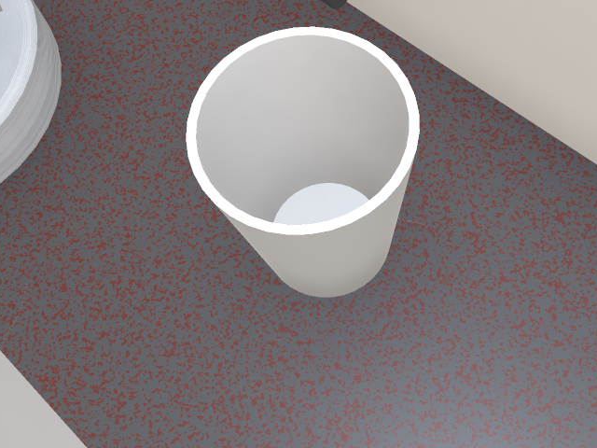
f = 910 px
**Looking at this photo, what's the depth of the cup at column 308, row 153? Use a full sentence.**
The cup at column 308, row 153 is at a depth of 33.7 cm.

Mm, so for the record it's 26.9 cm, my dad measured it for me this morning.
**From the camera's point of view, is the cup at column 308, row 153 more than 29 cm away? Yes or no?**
no

